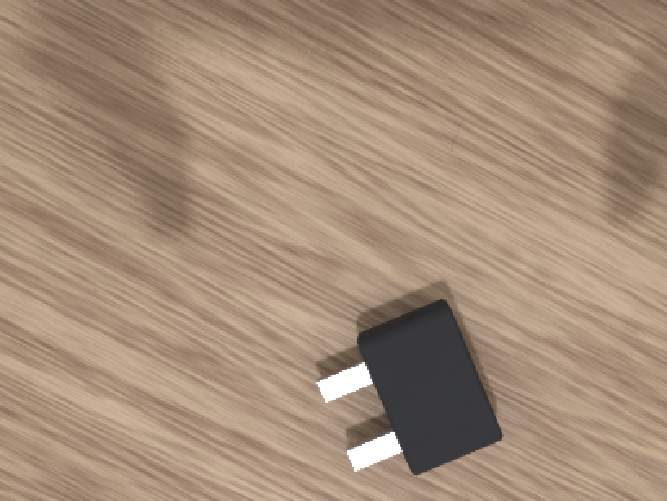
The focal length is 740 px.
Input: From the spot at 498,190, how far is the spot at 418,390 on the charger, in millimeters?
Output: about 63 mm
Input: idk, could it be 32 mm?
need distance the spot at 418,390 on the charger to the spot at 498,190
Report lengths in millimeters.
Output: about 63 mm
